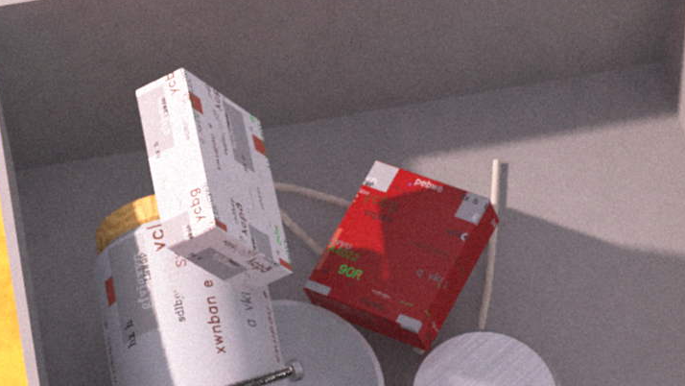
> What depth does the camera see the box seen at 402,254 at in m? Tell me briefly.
Roughly 1.35 meters.
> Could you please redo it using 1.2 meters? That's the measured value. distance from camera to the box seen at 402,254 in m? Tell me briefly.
The camera is 1.2 meters from the box seen at 402,254.
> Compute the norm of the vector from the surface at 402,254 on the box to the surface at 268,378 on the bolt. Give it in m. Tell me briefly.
0.12 meters
